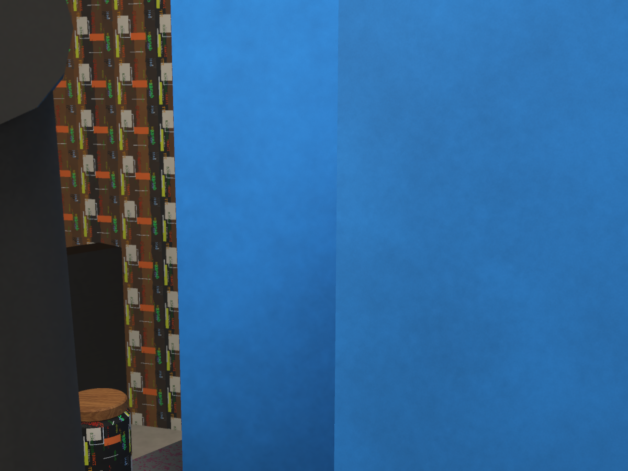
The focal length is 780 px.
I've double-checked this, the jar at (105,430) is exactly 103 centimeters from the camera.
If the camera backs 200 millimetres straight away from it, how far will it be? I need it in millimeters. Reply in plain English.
That comes to 1230 millimetres.
